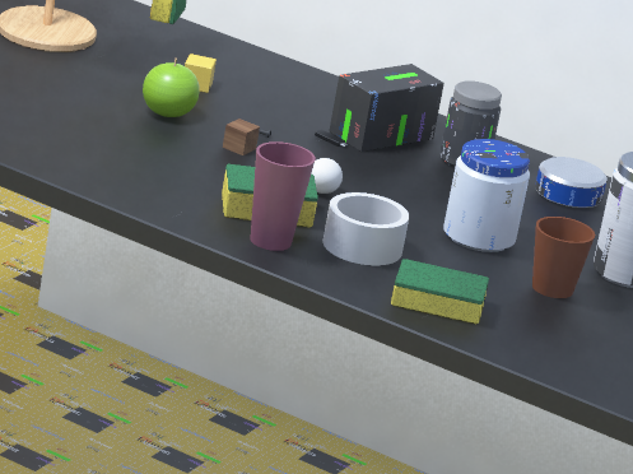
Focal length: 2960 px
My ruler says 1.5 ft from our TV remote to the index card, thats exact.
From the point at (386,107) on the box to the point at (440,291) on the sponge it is 1.5 ft.
